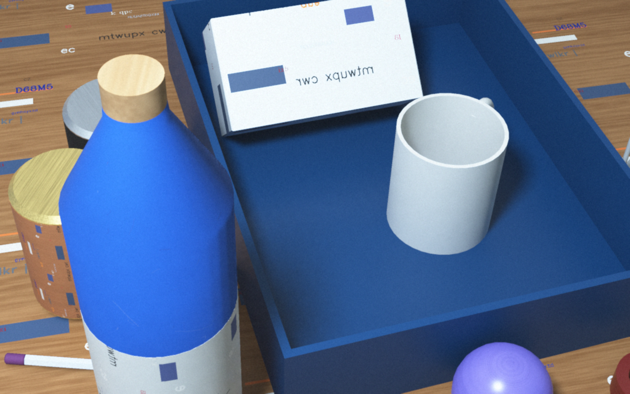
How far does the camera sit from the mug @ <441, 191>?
About 747 millimetres.
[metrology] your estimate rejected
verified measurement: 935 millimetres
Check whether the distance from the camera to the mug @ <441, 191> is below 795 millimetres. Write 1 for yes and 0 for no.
0
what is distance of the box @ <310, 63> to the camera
About 1052 millimetres.
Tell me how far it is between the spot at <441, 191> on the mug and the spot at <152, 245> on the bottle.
About 398 millimetres.
